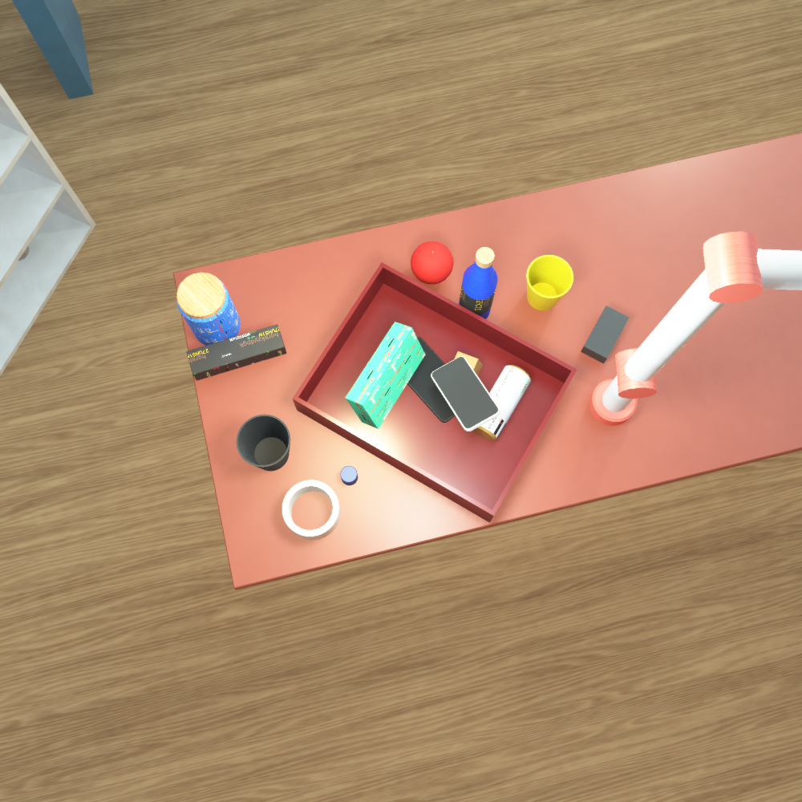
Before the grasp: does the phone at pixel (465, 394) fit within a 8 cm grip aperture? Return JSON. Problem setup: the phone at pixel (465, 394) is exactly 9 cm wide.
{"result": false}
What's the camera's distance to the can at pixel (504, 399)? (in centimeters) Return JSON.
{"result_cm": 215}
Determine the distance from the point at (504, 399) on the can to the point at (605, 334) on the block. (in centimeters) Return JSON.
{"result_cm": 31}
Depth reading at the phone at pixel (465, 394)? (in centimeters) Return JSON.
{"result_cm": 210}
